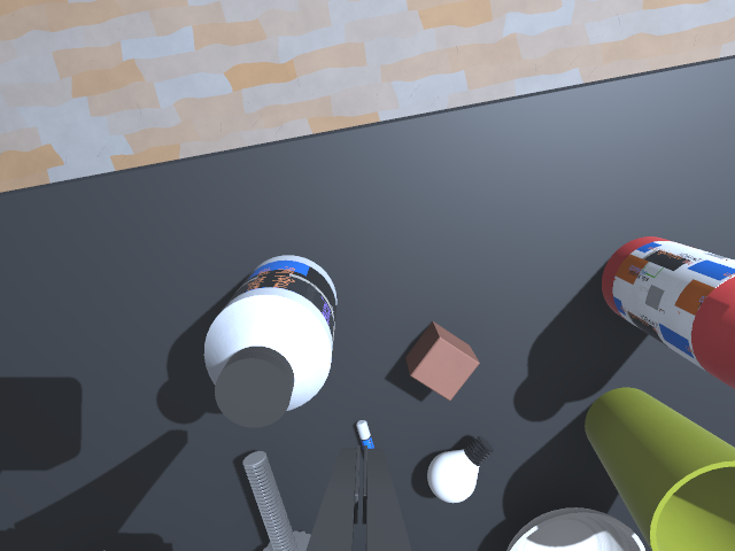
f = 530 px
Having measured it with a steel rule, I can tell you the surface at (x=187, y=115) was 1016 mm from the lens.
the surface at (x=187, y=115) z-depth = 1016 mm.
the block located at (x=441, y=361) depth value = 292 mm.
